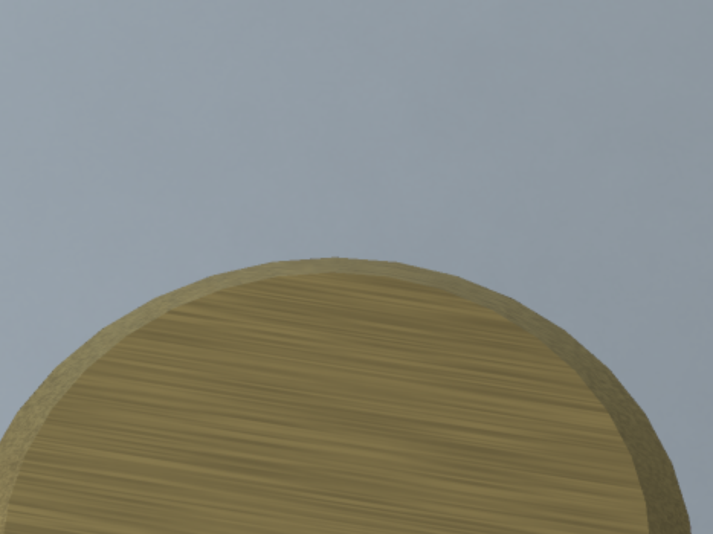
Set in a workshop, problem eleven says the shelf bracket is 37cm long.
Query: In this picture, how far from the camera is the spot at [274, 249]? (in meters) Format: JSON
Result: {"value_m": 0.769}
